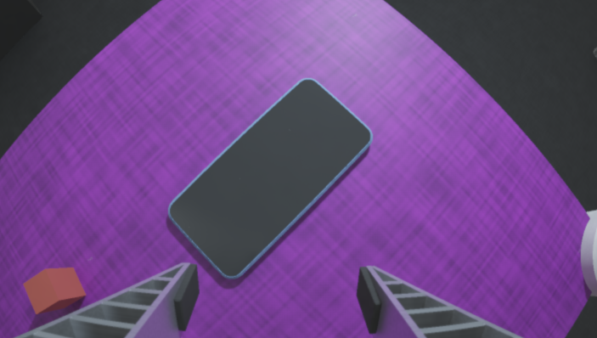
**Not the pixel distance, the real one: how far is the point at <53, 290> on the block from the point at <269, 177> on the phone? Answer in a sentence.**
Measured point to point, the point at <53, 290> on the block and the point at <269, 177> on the phone are 0.181 m apart.

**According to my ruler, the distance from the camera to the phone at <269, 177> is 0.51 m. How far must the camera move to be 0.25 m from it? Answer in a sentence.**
It works out to 0.26 m.

